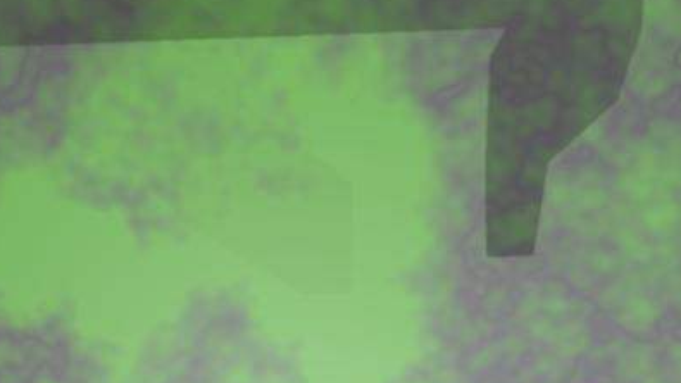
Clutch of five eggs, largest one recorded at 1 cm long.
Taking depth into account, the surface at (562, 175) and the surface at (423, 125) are 2.4 cm apart.
